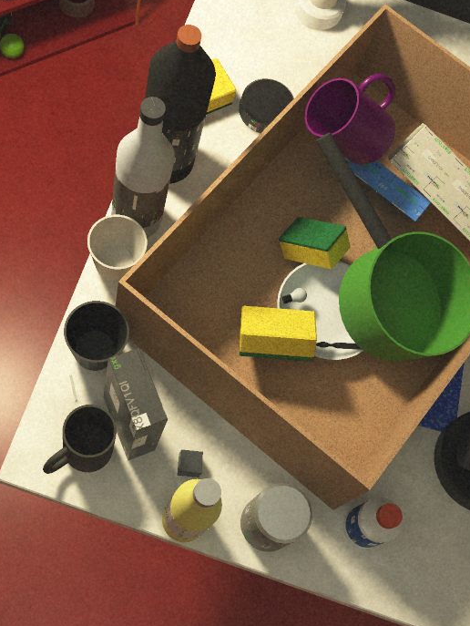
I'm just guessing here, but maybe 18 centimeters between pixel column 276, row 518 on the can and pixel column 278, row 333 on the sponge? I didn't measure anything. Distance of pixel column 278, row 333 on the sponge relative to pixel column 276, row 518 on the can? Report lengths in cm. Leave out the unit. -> 24.4
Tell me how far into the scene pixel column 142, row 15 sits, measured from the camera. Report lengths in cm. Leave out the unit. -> 253.5
